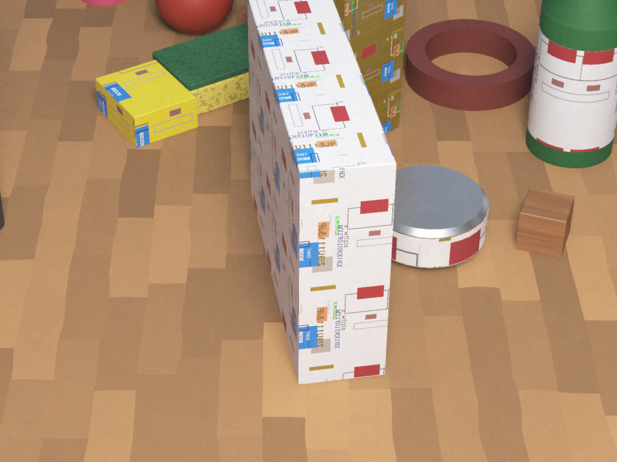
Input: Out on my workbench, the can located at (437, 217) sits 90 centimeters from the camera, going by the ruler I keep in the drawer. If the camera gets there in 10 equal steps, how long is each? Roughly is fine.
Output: 9 centimeters.
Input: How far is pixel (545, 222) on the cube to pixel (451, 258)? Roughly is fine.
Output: About 6 centimeters.
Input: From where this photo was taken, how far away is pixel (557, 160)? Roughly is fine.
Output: About 99 centimeters.
